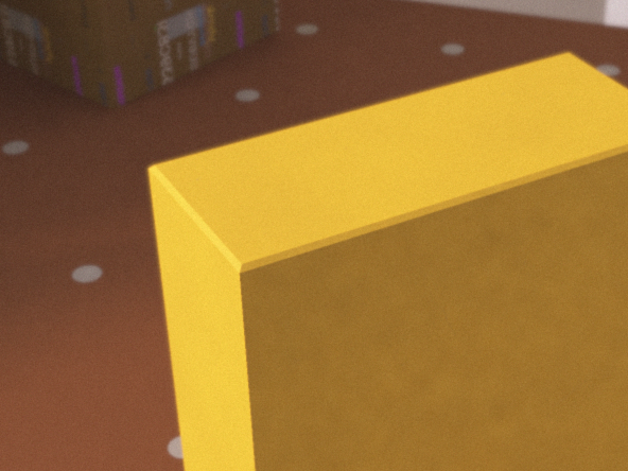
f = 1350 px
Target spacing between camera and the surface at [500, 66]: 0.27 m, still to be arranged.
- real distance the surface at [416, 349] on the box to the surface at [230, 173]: 0.04 m
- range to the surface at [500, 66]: 0.45 m
